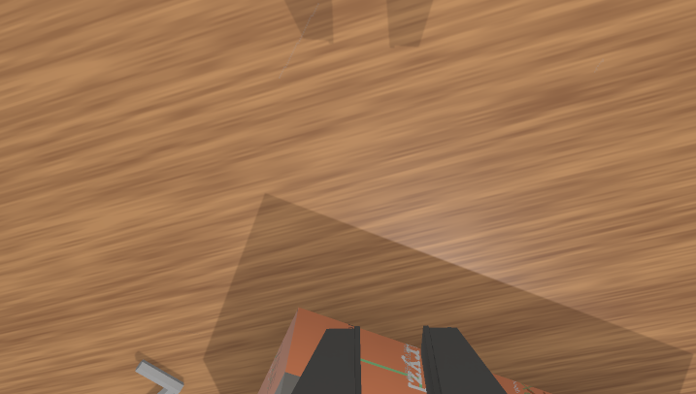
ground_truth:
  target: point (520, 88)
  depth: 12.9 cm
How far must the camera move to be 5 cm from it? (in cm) 7.9
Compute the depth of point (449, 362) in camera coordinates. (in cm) 9.6
